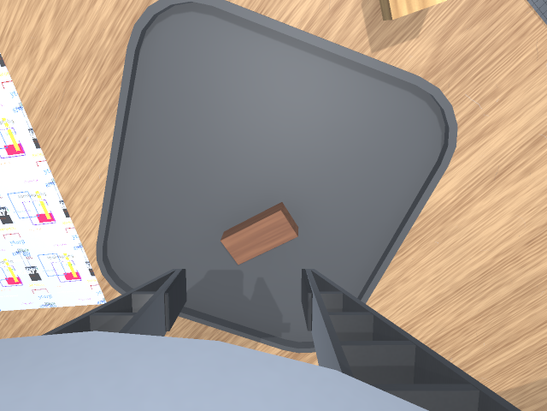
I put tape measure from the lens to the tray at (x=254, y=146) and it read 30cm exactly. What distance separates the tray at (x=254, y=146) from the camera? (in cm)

30cm

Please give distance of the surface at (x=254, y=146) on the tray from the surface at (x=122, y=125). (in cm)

10cm

